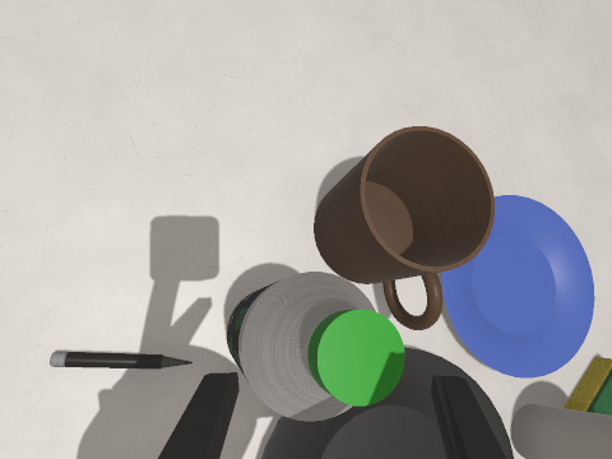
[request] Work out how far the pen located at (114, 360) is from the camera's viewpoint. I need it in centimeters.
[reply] 29.9
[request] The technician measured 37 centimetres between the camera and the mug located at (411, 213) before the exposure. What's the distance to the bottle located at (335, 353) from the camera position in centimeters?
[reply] 13.7
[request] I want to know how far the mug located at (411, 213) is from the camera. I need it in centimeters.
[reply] 37
